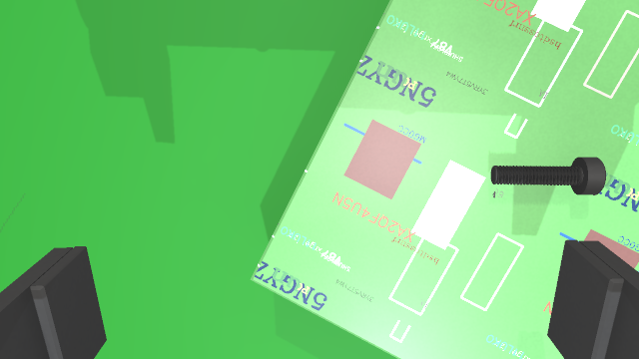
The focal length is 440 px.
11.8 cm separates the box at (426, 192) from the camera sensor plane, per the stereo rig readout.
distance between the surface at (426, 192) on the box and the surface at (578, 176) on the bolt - 3.6 cm.
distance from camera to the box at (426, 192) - 11.8 cm.
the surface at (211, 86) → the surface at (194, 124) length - 1.5 cm.
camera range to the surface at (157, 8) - 15.1 cm.
